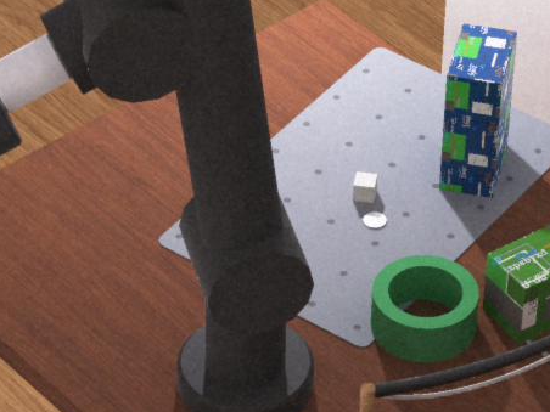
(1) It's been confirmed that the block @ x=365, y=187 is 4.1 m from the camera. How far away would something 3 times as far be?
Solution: Going by the figure you gave, it's 12.3 m.
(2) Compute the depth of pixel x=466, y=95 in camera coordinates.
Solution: Measured from the camera, pixel x=466, y=95 is 4.01 m away.
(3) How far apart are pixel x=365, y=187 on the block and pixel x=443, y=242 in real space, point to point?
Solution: A straight line from pixel x=365, y=187 on the block to pixel x=443, y=242 would be 0.14 m long.
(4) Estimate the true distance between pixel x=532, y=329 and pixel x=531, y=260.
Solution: The 3D distance between pixel x=532, y=329 and pixel x=531, y=260 comes to 0.1 m.
